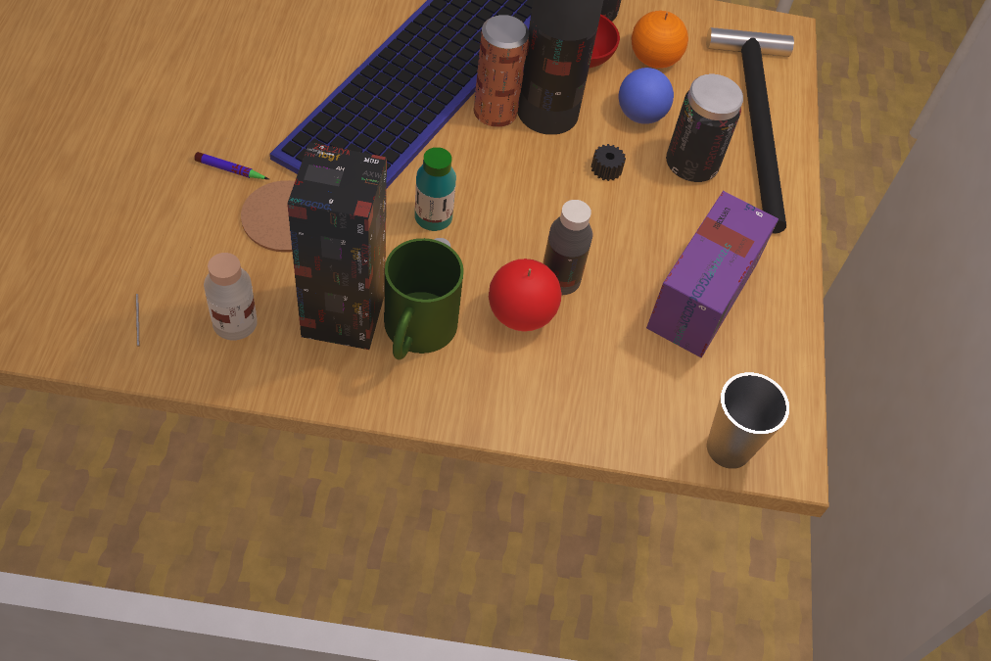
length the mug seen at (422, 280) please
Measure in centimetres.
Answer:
11.7 centimeters
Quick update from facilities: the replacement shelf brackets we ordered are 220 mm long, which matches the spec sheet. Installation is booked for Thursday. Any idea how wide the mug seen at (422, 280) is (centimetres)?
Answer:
7.4 centimeters
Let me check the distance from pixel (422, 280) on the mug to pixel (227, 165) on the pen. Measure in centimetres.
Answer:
26.9 centimeters
